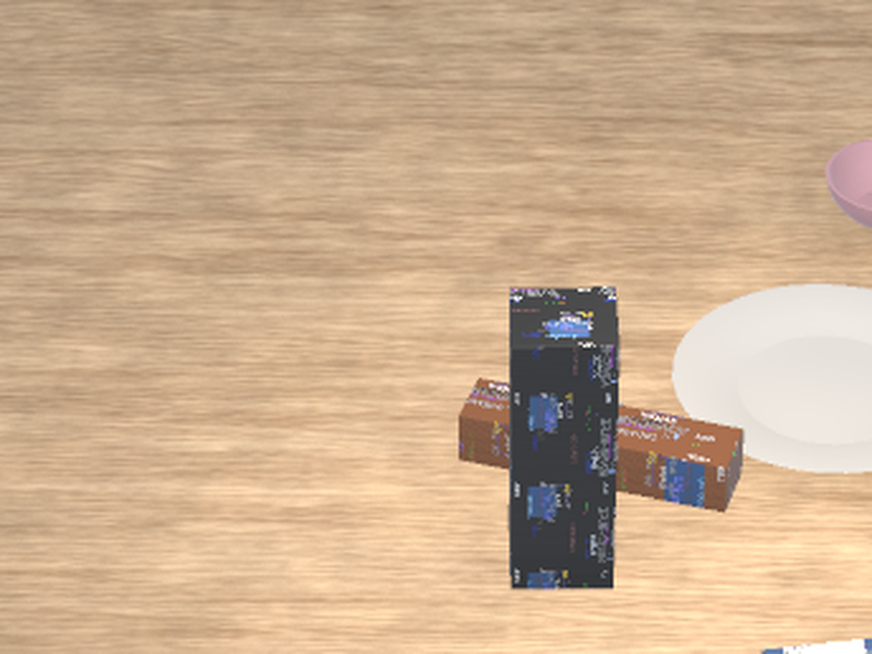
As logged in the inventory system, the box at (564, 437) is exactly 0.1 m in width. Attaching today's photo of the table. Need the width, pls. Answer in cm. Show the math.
Actual size ≈ 10.0 cm (your figure)
So the width is 10.0 cm.
